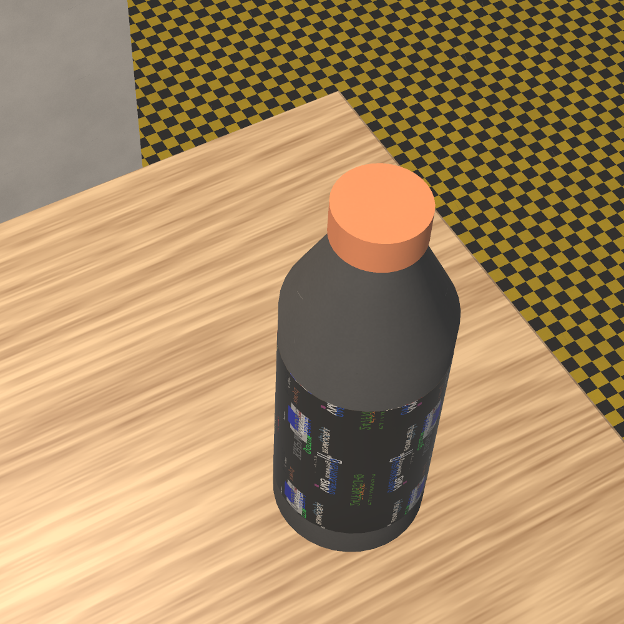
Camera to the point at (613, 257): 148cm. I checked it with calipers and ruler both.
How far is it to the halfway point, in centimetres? 74cm.
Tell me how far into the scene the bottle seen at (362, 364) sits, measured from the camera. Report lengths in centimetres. ~40.8cm.
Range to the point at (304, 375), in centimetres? ~42.3cm.
